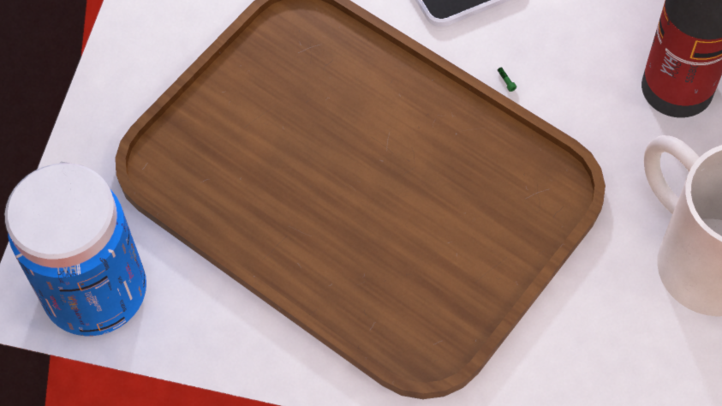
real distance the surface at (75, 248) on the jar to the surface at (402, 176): 9.2 inches
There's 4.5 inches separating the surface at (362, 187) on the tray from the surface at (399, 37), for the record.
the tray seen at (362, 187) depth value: 35.2 inches
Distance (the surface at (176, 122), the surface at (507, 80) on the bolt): 8.7 inches
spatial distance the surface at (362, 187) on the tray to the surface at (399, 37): 4.5 inches
